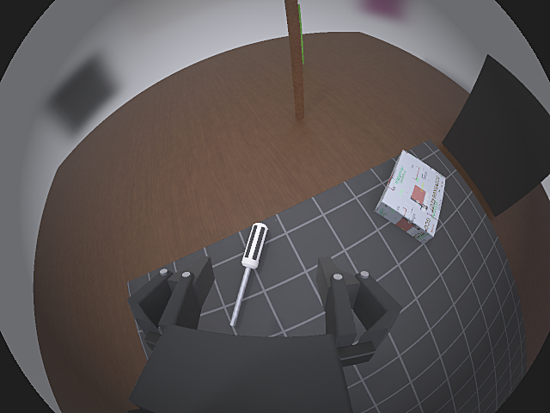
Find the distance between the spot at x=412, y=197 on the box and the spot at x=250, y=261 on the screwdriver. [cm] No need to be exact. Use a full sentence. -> In the real scene, the spot at x=412, y=197 on the box and the spot at x=250, y=261 on the screwdriver are separated by 23 centimetres, point to point.
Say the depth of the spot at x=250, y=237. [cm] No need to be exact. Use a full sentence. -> In camera coordinates, the spot at x=250, y=237 has a depth of 23 centimetres.
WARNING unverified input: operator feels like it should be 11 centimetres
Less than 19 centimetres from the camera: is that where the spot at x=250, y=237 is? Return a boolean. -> False
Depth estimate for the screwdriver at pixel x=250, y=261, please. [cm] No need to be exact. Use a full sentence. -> The distance from the camera to the screwdriver at pixel x=250, y=261 is 22 centimetres.
